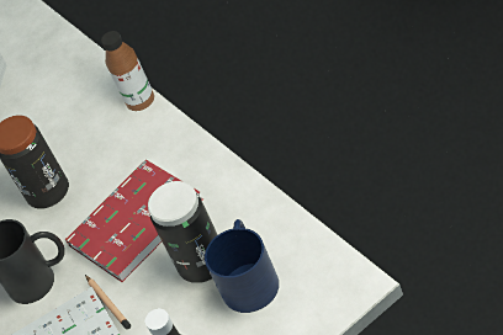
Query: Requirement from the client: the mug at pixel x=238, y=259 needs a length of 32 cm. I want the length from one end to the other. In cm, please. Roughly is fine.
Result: 12
